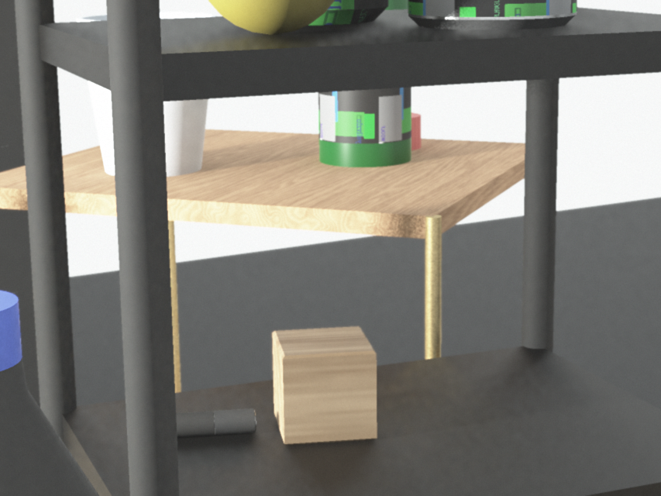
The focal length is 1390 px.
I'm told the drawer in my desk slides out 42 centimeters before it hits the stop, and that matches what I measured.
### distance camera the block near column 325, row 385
It's 58.6 centimeters away.

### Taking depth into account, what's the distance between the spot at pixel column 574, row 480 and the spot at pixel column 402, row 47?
Around 19.3 centimeters.

